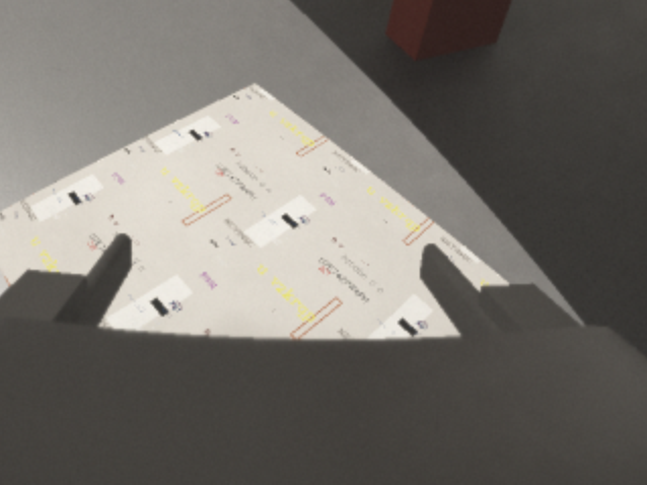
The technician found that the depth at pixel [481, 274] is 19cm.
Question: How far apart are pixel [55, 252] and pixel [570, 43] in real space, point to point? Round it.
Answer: about 199cm

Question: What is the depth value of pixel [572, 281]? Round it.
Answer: about 107cm

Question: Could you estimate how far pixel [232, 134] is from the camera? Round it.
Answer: about 21cm

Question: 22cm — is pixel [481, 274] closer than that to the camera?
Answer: yep

